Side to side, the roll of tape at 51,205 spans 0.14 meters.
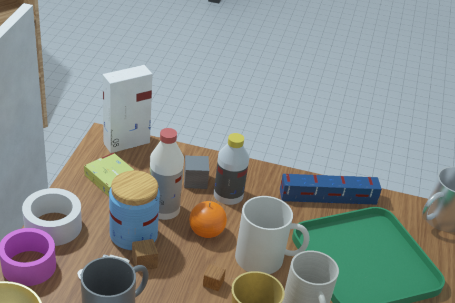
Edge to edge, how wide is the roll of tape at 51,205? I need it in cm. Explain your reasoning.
True size ≈ 14.0 cm (as stated)
So the width is 14.0 cm.
